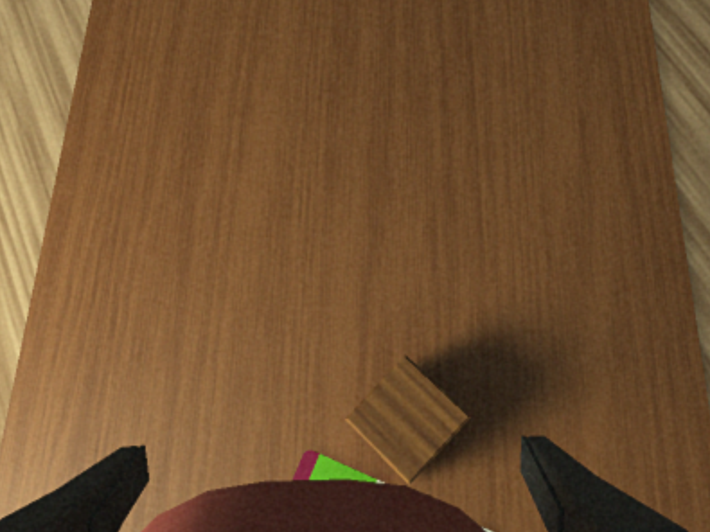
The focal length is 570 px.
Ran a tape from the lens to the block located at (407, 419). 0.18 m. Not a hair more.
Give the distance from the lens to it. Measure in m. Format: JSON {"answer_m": 0.18}
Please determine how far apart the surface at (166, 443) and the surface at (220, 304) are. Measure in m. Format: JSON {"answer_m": 0.06}
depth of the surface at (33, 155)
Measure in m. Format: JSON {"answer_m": 0.27}
